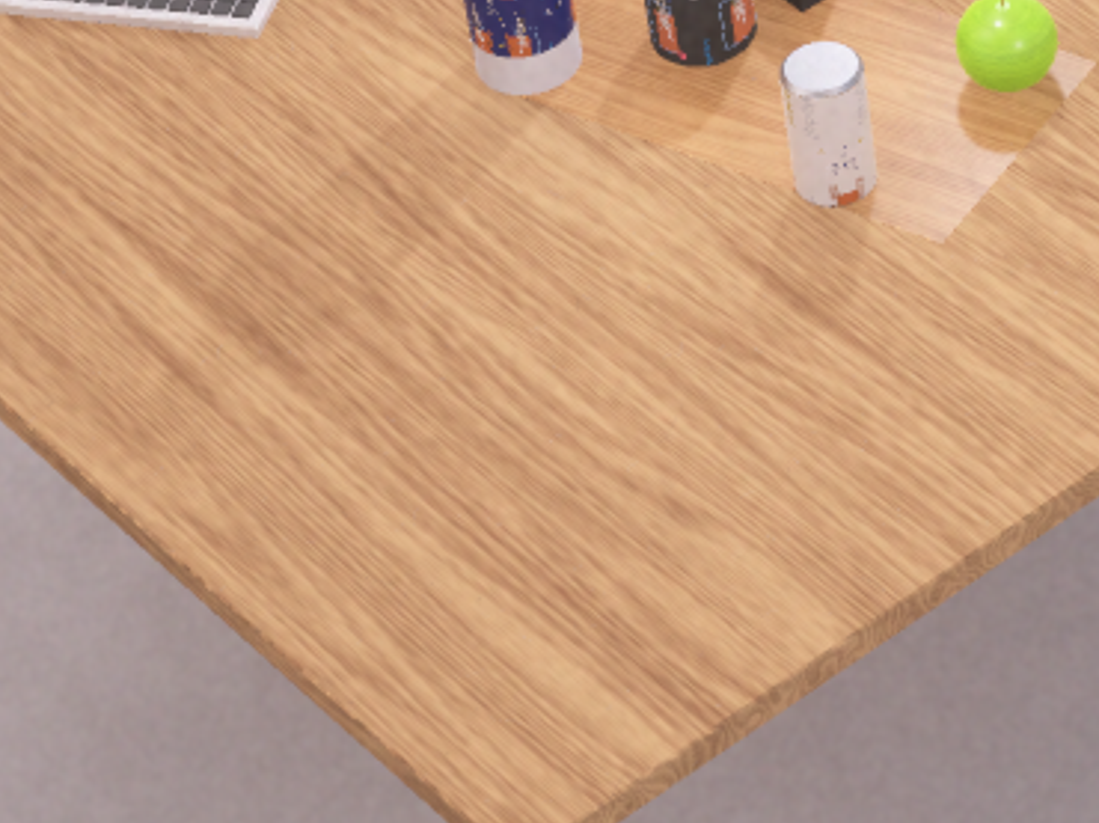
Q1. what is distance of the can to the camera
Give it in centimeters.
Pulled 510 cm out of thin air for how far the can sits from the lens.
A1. About 430 cm.

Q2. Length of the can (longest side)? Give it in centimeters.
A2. About 13 cm.

